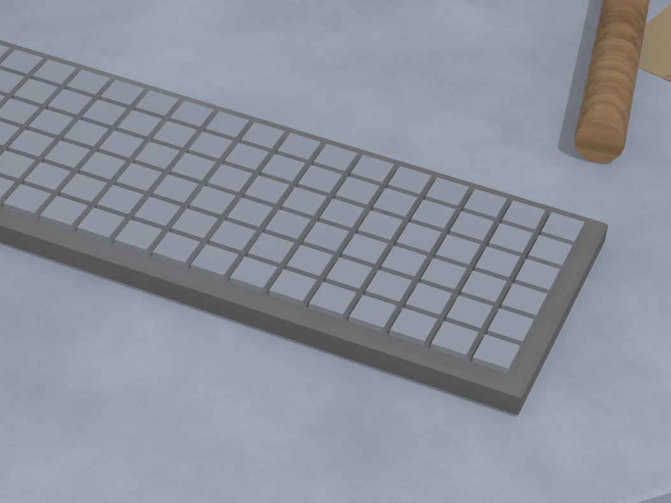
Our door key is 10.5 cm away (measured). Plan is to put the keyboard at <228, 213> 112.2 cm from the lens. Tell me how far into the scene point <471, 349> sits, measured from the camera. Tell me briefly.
Somewhere near 84 cm.
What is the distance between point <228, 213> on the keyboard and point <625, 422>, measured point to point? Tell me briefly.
Roughly 20.6 cm.
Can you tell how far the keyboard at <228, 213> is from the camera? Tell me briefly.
90 cm from the camera.
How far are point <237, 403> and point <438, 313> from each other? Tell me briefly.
It comes to 9.8 cm.
